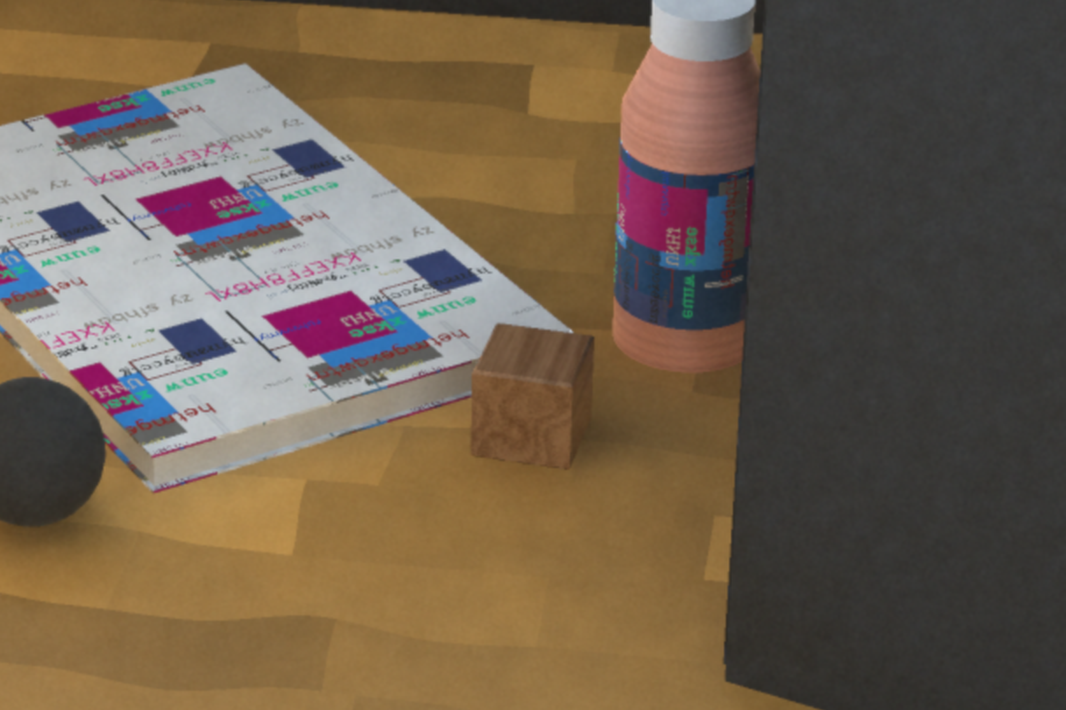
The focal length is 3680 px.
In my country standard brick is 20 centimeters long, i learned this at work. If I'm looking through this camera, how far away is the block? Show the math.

Real size ≈ 3.7 cm
Endpoints: (472, 387), (592, 404)
Apparent size = √((592 - 472)² + (404 - 387)²) = 121 px
Depth = focal length · real size / apparent size = 3680 · 3.7 / 121 = 112.5 cm
